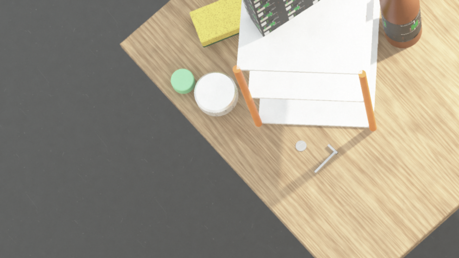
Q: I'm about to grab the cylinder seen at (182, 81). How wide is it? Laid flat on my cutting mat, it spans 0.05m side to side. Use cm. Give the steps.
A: Physical span ≈ 5.0 cm (your figure)
So the width is 5.0 cm.
